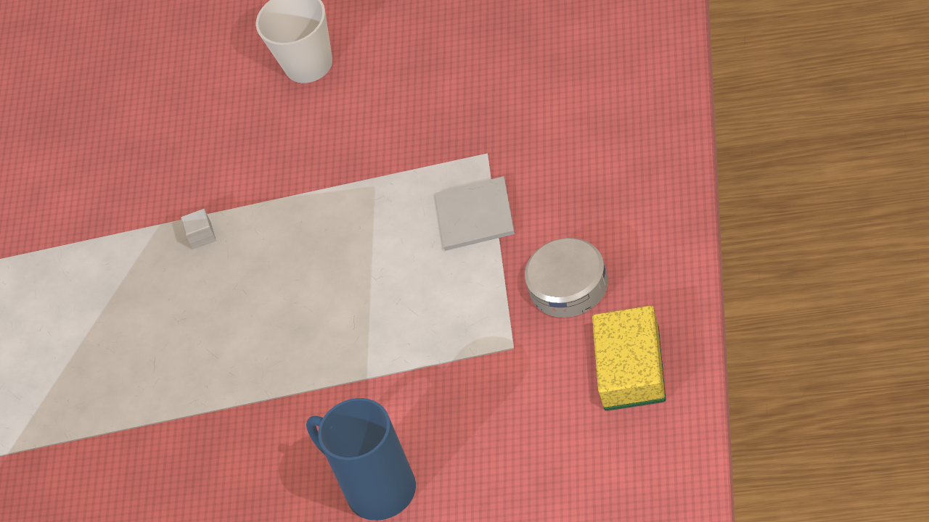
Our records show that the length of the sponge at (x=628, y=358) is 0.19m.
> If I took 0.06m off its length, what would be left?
That would be 0.13m.
